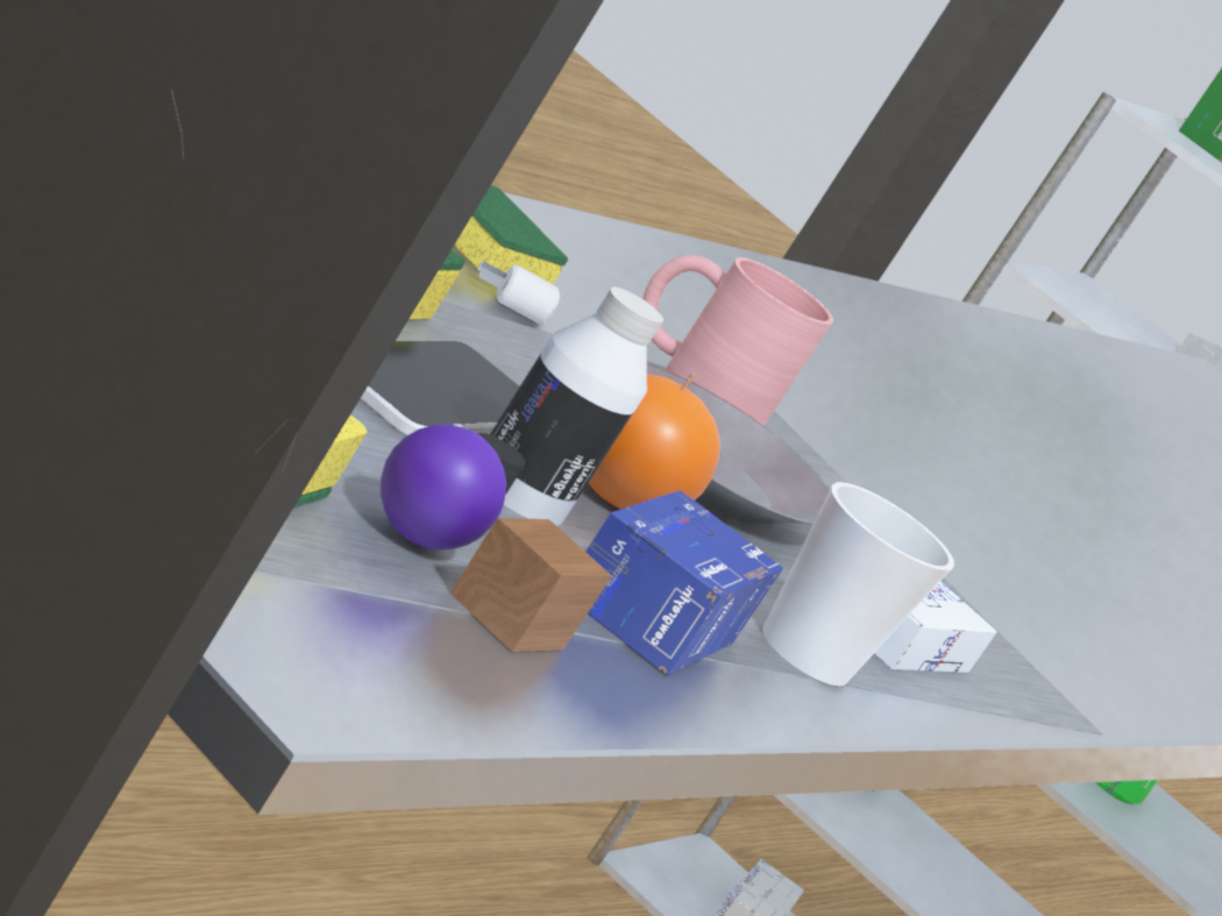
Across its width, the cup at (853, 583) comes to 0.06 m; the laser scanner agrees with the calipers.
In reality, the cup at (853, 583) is 0.06 m wide.
